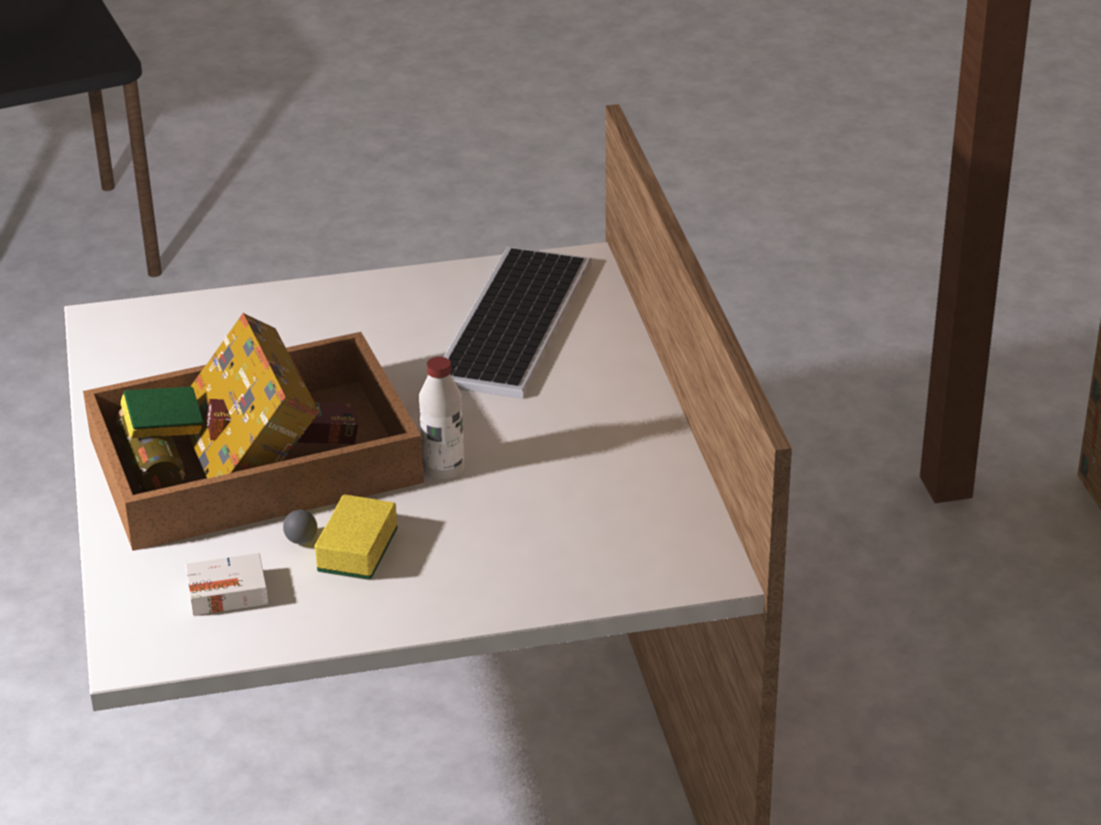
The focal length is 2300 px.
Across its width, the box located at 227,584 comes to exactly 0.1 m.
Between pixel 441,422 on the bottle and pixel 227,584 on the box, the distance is 0.4 m.
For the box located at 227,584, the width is 0.1 m.
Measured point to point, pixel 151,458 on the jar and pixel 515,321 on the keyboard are 0.7 m apart.
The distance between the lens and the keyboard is 3.6 m.
